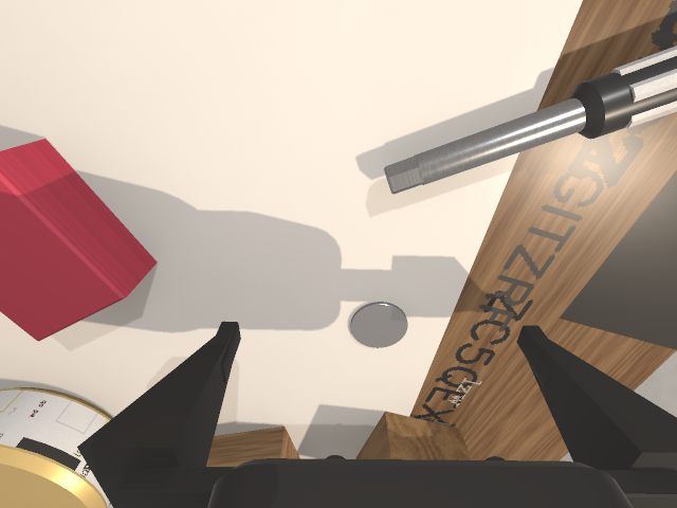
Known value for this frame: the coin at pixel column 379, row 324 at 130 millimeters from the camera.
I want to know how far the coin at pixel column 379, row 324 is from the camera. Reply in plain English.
You said it's 130 millimeters.
